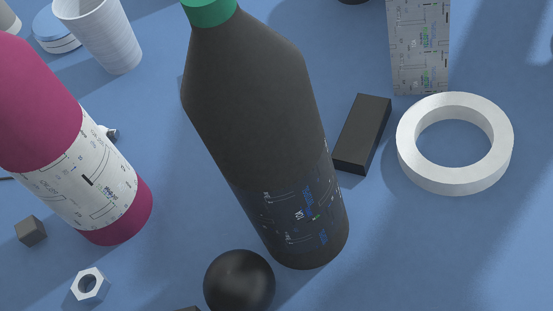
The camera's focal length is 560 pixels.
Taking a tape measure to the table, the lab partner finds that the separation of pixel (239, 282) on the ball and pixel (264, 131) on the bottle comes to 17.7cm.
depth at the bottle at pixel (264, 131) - 35.8cm
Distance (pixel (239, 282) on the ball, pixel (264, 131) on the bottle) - 17.7cm
